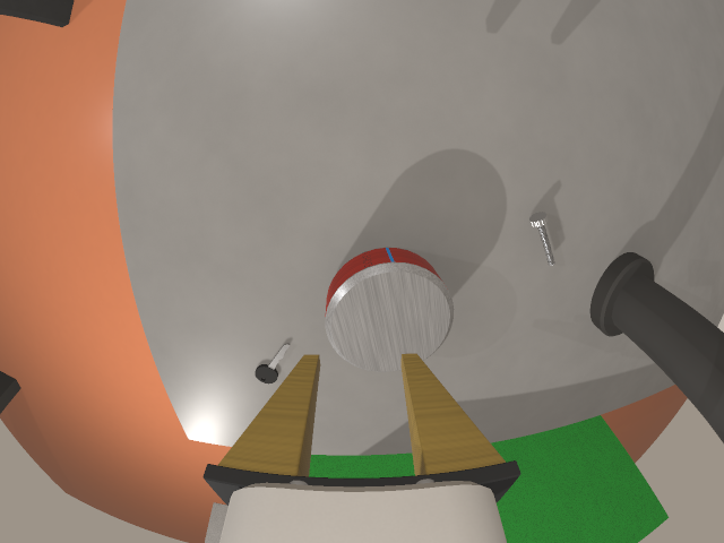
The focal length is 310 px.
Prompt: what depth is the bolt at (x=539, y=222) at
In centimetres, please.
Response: 19.2 cm

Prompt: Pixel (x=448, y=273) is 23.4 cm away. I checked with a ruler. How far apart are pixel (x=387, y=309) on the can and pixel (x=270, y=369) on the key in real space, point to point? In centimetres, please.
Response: 13.1 cm

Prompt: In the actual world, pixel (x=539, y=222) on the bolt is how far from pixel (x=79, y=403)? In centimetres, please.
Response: 268.1 cm

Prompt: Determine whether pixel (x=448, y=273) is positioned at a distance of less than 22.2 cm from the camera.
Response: no

